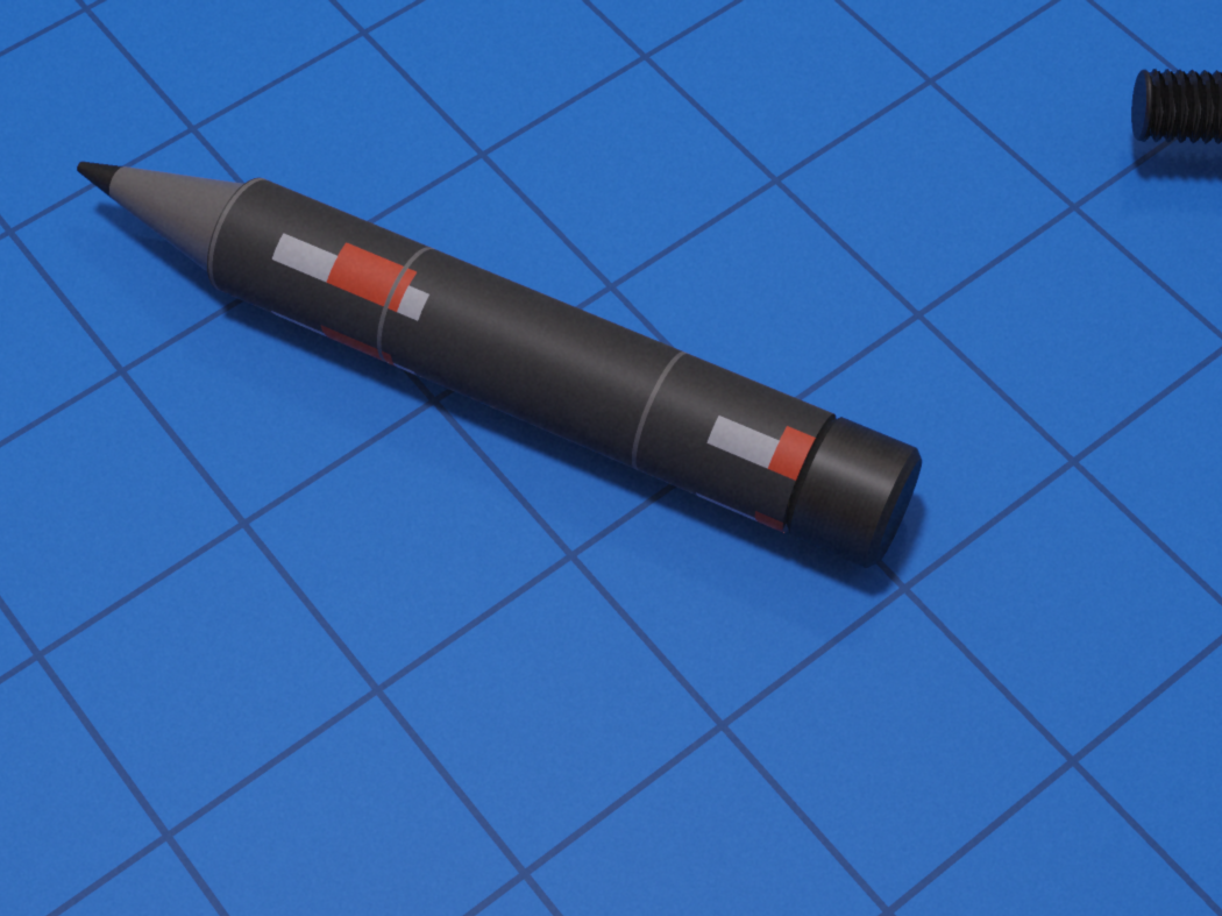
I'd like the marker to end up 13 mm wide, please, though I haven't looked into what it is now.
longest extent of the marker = 119 mm.
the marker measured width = 15 mm.
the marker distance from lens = 247 mm.
